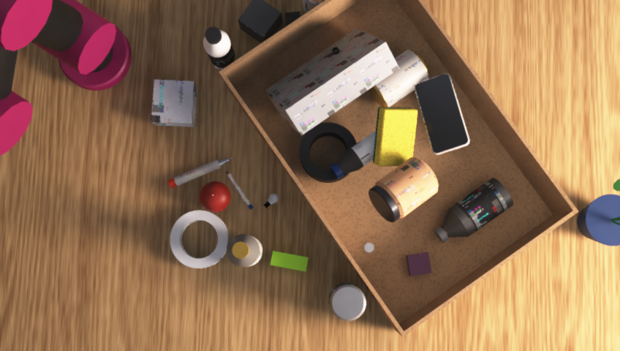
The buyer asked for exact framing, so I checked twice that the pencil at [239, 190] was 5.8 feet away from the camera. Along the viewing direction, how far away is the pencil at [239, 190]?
5.8 feet
